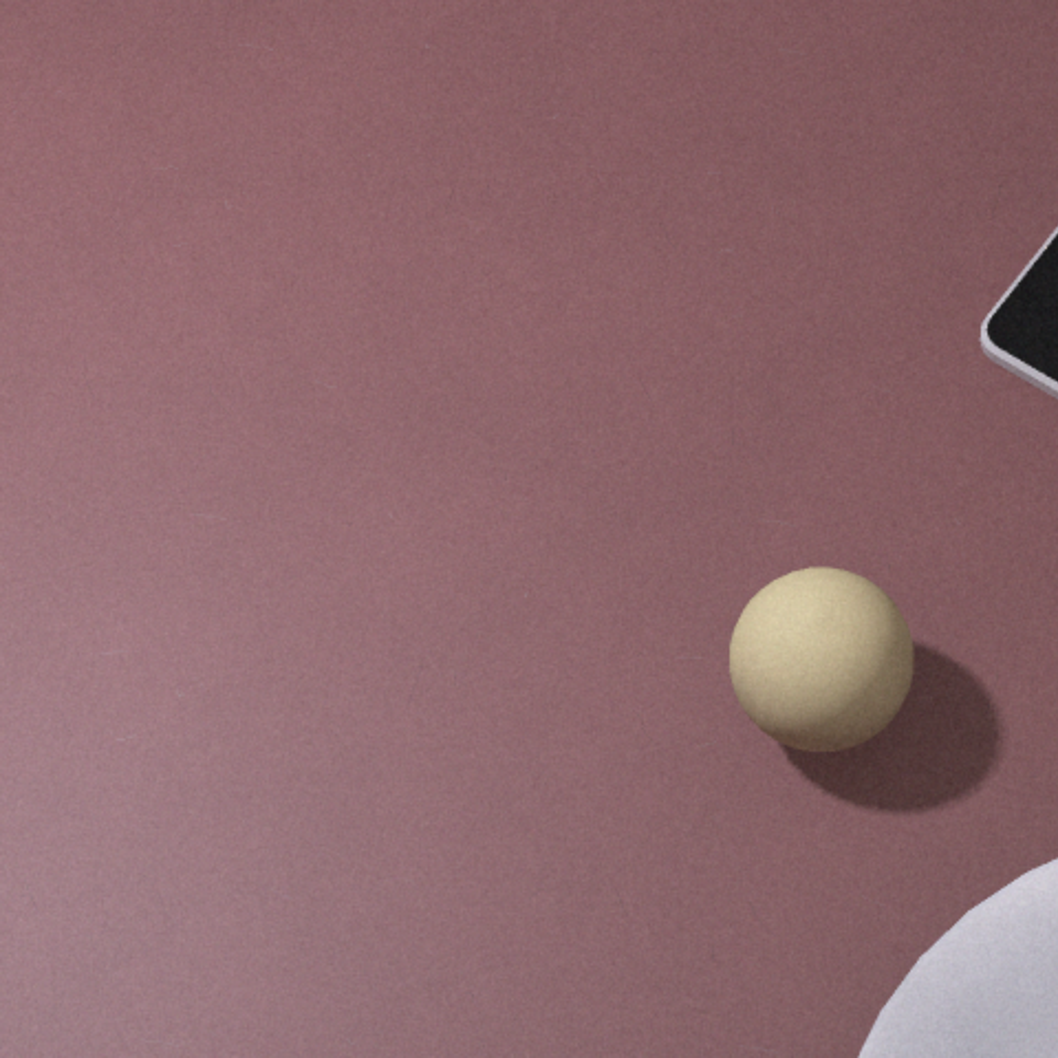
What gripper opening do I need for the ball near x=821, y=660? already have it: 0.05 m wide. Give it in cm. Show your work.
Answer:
Actual size ≈ 5.0 cm (as stated)
No estimate is needed, so the answer is 5.0 cm.
